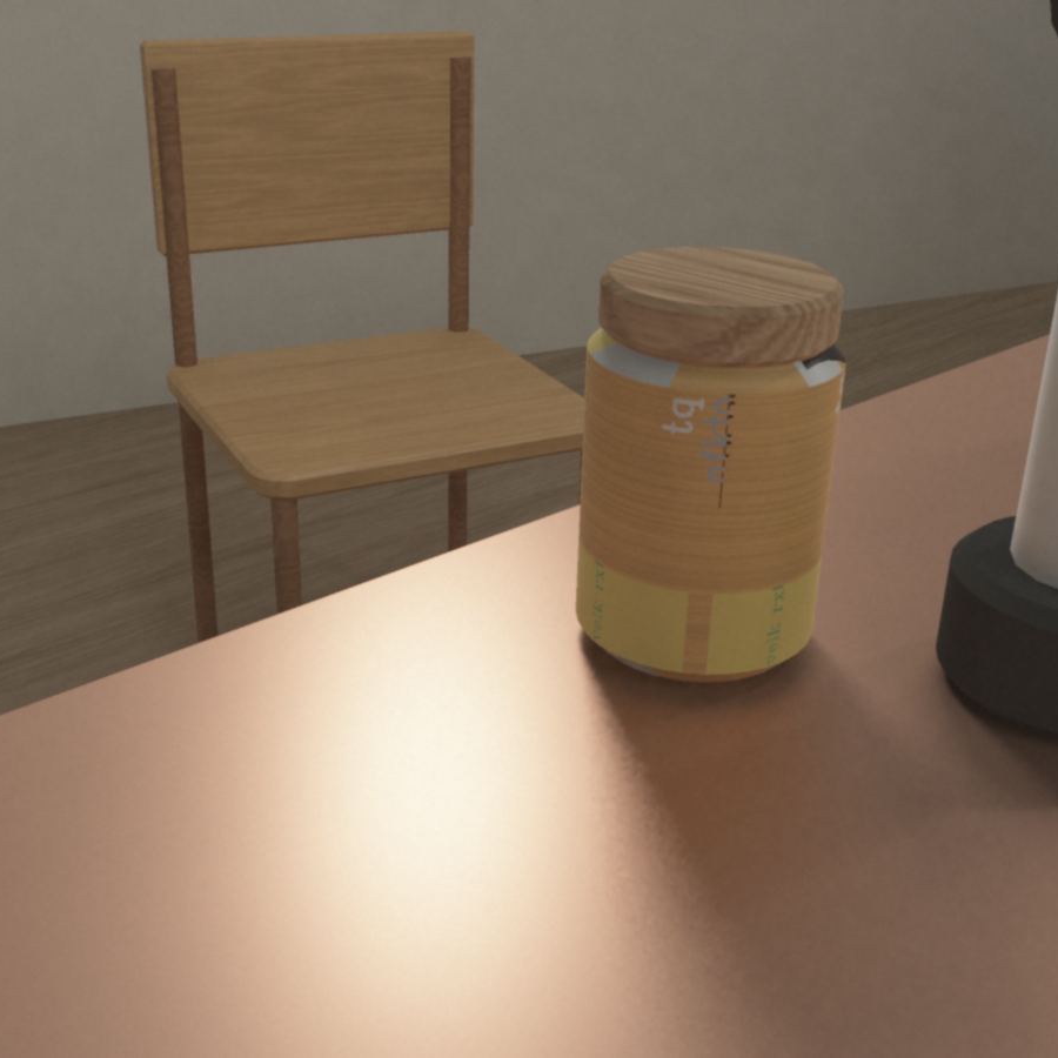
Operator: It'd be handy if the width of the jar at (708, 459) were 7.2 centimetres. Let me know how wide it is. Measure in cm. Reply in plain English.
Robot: For the jar at (708, 459), the width is 6.3 centimetres.
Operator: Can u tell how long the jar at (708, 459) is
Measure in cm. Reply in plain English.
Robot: The overall length of the jar at (708, 459) works out to 11.4 centimetres.
